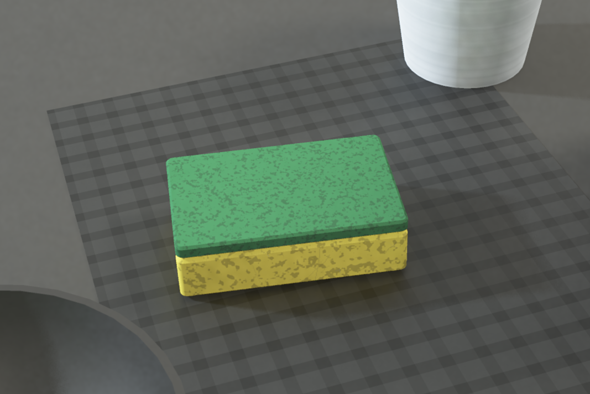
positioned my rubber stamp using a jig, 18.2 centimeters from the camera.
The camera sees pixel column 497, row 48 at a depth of 55.8 centimeters.
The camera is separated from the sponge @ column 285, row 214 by 45.9 centimeters.
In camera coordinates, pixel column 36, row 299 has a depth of 40.7 centimeters.
